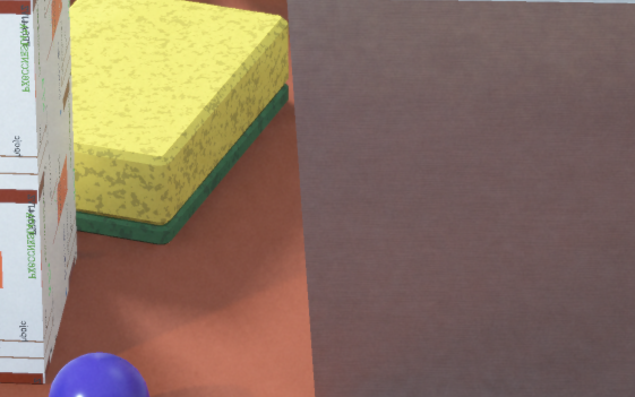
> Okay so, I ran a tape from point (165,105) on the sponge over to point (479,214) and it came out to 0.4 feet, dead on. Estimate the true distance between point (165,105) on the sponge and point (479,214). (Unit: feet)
0.4 feet
